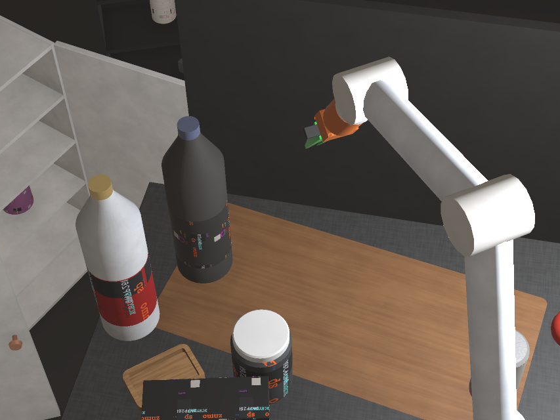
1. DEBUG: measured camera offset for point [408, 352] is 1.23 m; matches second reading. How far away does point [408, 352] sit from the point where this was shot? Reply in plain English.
According to the information above, 1.23 m.
